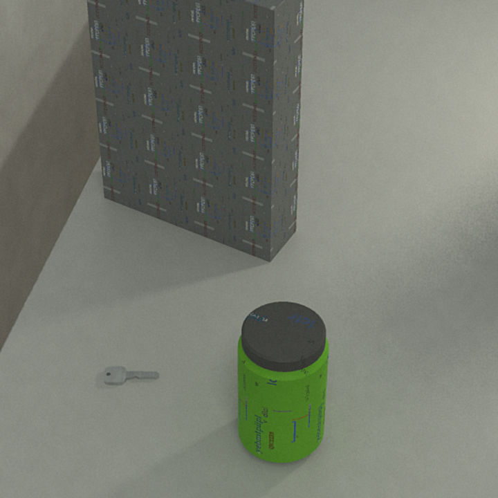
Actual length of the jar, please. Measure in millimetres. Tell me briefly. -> The longest visible dimension of the jar is 140 mm.
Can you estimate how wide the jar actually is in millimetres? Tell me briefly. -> The true width of the jar is 72 mm.
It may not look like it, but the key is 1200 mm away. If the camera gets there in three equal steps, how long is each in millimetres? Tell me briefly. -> That would be 400 mm.
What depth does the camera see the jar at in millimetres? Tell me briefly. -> The jar sits 1068 mm from the camera.
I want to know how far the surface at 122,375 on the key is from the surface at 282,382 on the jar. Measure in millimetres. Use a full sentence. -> The surface at 122,375 on the key and the surface at 282,382 on the jar are 195 mm apart.
